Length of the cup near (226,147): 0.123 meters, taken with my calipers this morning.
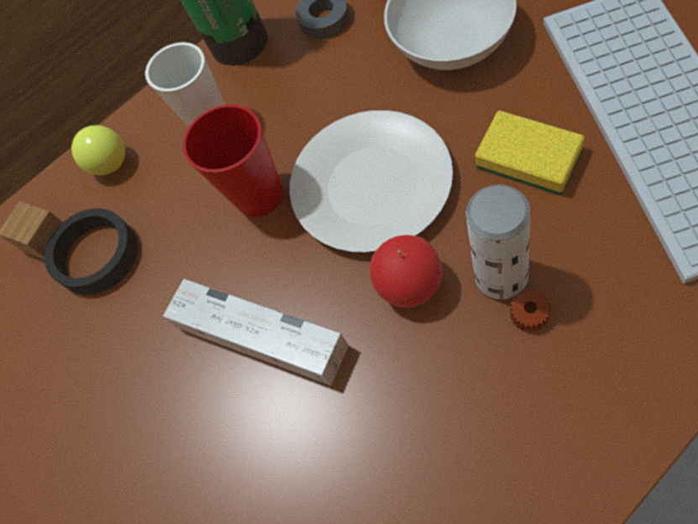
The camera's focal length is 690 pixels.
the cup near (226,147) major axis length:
0.123 meters
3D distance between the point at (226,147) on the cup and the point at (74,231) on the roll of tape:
0.211 meters
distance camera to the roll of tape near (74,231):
0.79 meters
